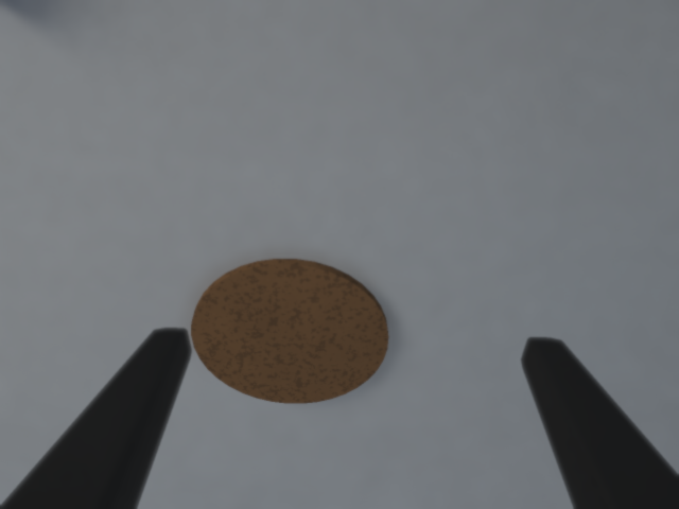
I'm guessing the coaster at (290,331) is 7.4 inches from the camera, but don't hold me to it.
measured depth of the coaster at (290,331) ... 8.6 inches
